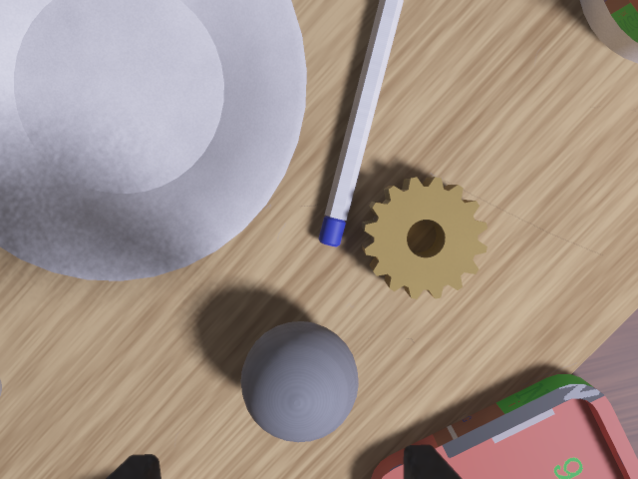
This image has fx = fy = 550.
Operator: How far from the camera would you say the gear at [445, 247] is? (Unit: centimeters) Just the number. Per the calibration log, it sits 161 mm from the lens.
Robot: 16.1
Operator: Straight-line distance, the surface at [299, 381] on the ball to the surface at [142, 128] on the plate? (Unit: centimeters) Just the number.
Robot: 9
